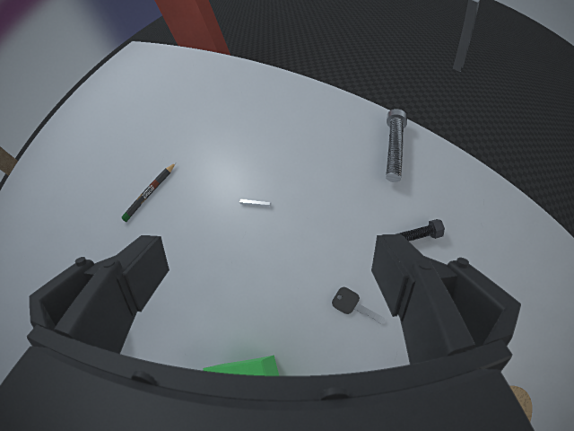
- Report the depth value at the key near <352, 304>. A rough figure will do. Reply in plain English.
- Estimated at 20 centimetres.
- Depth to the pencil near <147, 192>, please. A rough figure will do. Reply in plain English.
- Looks like 29 centimetres.
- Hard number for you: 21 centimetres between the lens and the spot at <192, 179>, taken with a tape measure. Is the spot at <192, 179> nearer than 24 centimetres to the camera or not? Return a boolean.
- true
